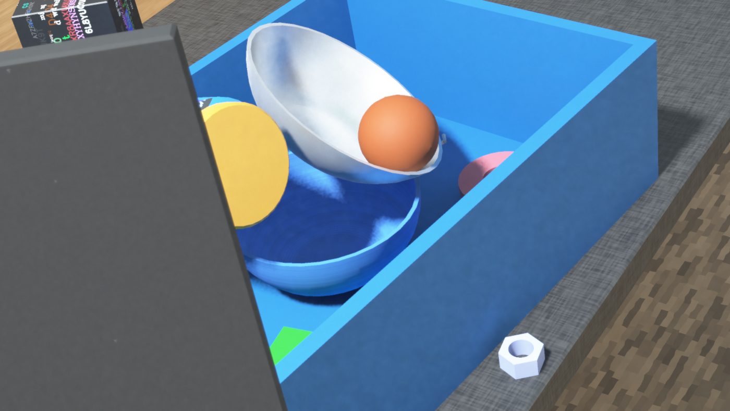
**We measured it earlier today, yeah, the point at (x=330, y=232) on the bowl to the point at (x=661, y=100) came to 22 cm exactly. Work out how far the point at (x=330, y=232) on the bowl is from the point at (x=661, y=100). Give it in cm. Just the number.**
22

